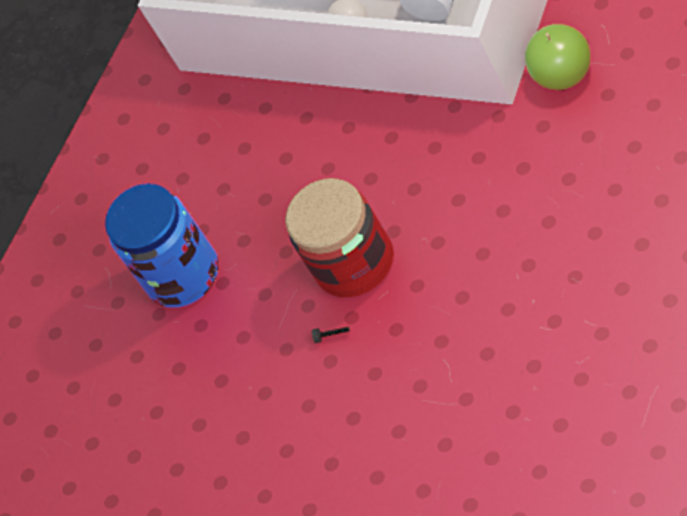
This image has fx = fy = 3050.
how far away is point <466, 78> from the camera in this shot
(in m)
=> Approximately 3.04 m
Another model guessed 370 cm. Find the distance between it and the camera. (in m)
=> Approximately 3.04 m
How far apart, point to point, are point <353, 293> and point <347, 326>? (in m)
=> Approximately 0.04 m
